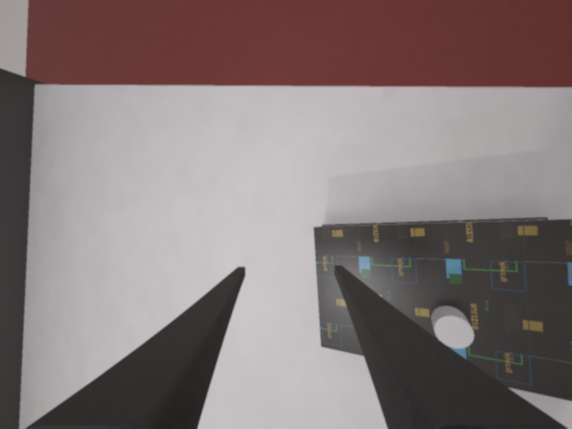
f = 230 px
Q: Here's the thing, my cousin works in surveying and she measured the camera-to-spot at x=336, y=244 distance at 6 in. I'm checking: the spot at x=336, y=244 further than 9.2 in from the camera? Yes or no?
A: No.
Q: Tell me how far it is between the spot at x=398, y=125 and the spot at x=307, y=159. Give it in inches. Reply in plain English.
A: 2.6 in
